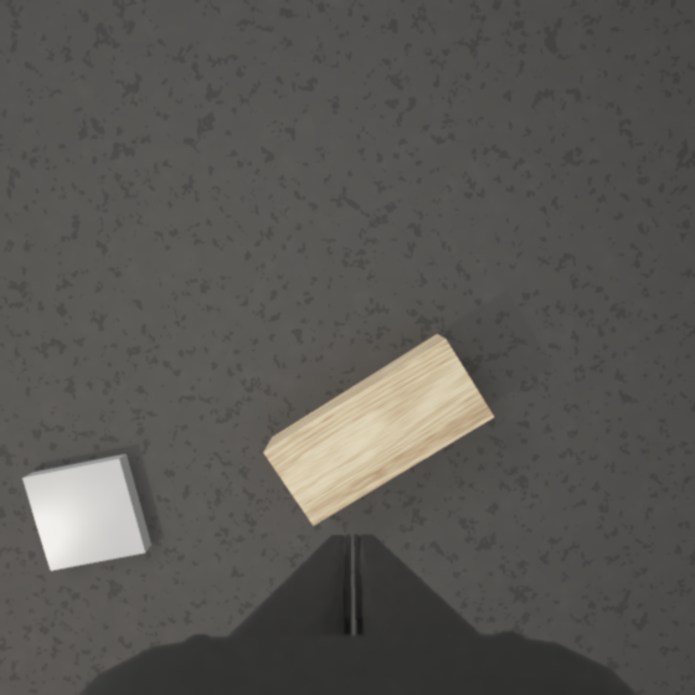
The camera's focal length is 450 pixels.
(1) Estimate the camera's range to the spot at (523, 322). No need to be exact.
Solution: 0.23 meters
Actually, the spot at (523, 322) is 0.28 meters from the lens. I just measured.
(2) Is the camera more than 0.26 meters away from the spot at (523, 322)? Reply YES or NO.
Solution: YES
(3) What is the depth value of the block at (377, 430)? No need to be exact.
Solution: 0.26 meters
